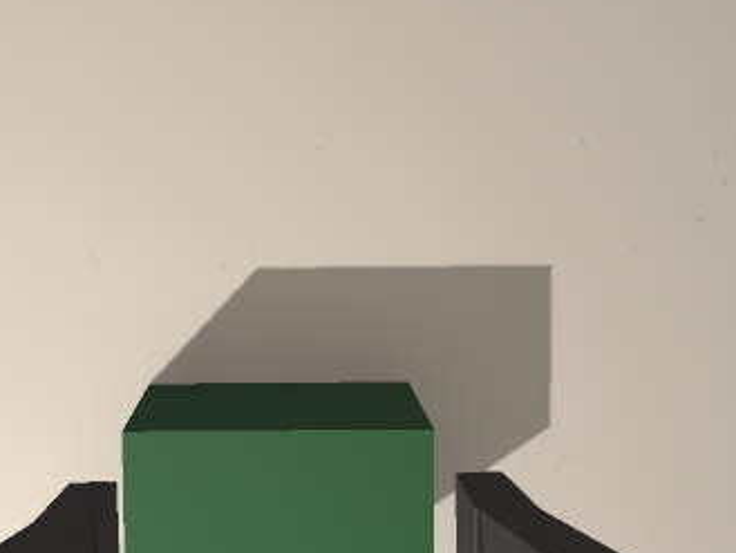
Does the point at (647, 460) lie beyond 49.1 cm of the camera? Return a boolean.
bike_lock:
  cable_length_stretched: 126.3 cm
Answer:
False
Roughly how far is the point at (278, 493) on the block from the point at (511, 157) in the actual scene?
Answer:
14.9 cm.
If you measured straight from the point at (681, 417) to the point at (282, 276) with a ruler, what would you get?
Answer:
16.1 cm.
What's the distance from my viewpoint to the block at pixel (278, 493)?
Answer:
28.9 cm.
